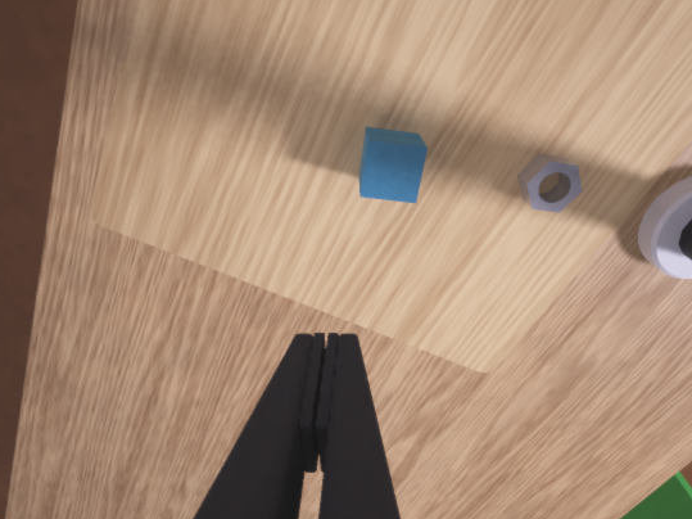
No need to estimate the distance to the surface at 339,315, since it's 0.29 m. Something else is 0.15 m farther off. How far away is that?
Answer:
0.44 m
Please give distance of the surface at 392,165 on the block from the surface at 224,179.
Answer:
approximately 0.1 m
